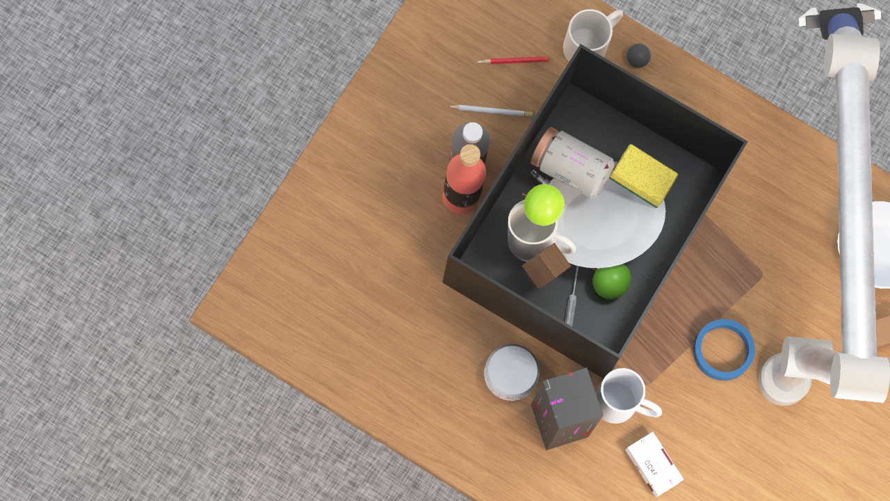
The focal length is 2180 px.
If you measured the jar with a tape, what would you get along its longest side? Around 0.12 meters.
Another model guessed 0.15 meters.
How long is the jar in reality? Around 0.12 meters.
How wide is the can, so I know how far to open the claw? Around 0.08 meters.
